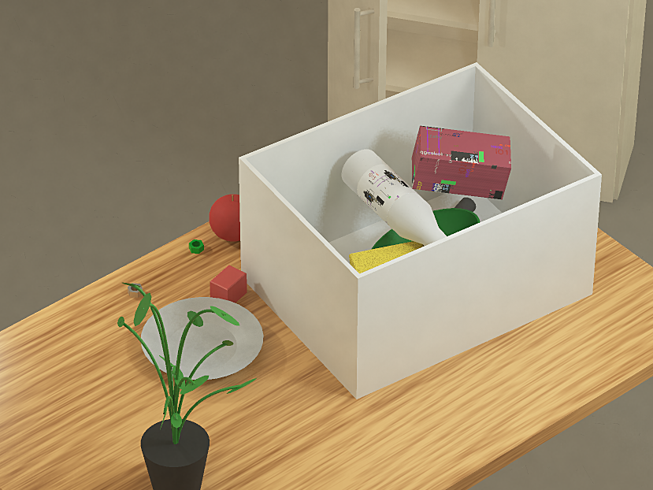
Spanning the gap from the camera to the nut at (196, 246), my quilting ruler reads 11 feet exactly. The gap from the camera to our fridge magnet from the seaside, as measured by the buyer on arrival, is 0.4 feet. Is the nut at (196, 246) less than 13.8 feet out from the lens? yes
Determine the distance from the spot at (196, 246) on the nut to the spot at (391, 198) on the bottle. approximately 0.8 feet
